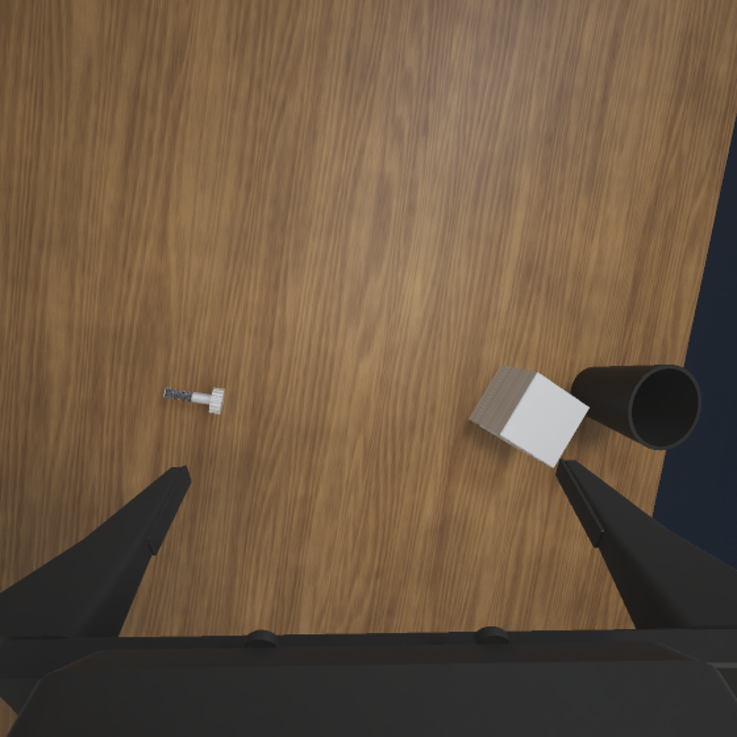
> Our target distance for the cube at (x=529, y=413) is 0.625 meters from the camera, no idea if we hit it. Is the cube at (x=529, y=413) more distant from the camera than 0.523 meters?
No
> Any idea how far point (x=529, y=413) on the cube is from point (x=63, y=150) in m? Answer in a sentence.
The straight-line distance between point (x=529, y=413) on the cube and point (x=63, y=150) is 0.376 meters.
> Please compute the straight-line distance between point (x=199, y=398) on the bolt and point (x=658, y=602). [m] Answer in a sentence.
Point (x=199, y=398) on the bolt and point (x=658, y=602) are 0.293 meters apart.
